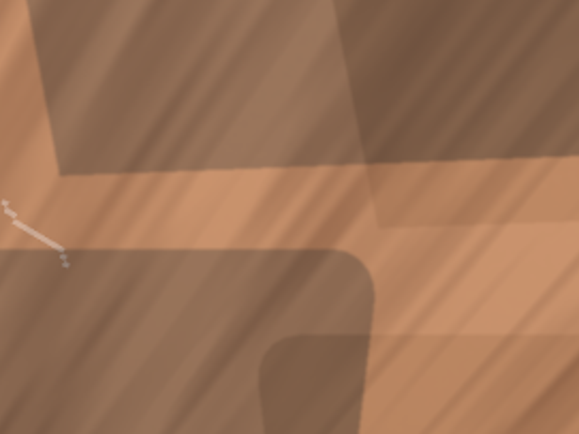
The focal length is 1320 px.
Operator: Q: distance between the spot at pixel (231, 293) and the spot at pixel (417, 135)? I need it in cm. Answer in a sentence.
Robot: The distance is about 2.1 cm.
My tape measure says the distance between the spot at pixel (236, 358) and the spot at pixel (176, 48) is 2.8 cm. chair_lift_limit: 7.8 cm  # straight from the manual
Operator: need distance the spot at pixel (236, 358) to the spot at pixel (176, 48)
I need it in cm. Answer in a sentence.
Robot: The answer is 2.8 cm.
